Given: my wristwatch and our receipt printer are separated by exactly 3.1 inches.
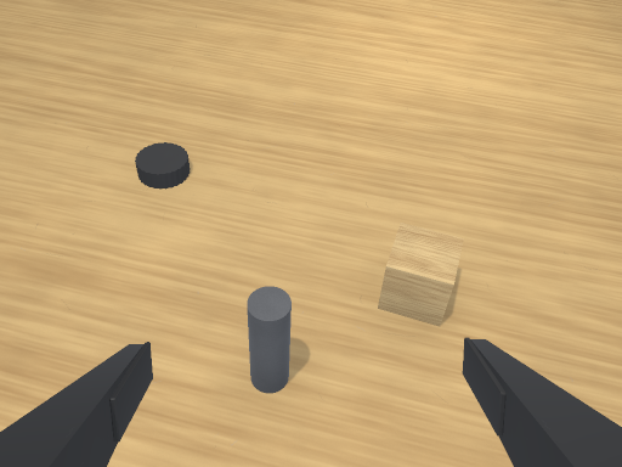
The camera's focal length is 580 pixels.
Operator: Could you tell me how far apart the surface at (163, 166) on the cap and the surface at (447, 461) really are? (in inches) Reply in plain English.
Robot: The 3D distance between the surface at (163, 166) on the cap and the surface at (447, 461) comes to 12.5 inches.
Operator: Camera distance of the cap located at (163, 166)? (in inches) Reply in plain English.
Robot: Seen from the camera, the cap located at (163, 166) lies at a depth of 19.4 inches.
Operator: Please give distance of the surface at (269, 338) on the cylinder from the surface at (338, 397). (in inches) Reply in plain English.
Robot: Straight-line distance, the surface at (269, 338) on the cylinder to the surface at (338, 397): 2.9 inches.
